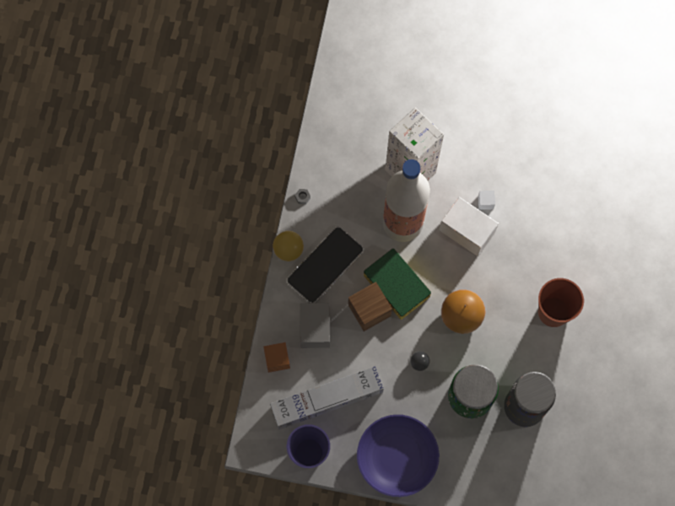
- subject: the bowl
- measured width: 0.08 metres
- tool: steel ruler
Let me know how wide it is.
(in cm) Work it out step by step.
Real size = 8.0 cm (as stated)
So the width is 8.0 cm.
